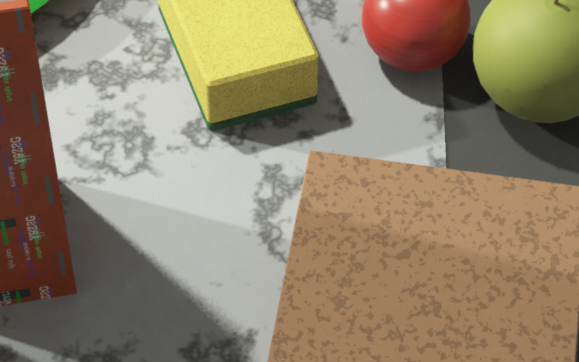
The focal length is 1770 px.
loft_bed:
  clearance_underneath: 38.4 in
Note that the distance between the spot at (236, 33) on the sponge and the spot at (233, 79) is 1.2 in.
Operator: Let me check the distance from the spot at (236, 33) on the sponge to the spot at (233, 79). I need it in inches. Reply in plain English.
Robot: From what you told me, 1.2 in.
